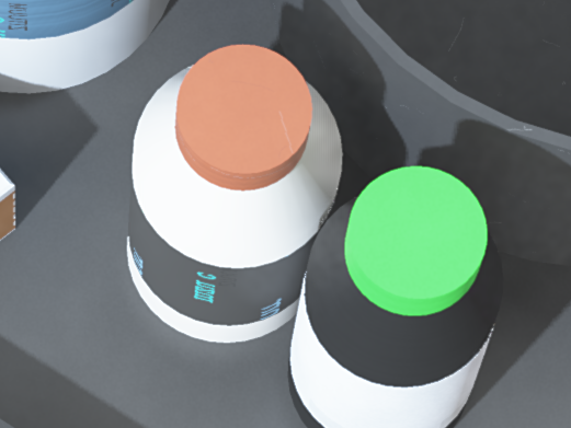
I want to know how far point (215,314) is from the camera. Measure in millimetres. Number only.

1096

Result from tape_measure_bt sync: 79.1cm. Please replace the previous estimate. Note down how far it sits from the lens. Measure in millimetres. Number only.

791

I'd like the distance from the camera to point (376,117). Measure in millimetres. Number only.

786

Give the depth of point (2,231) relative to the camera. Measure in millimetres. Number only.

806

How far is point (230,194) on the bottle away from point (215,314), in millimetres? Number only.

49

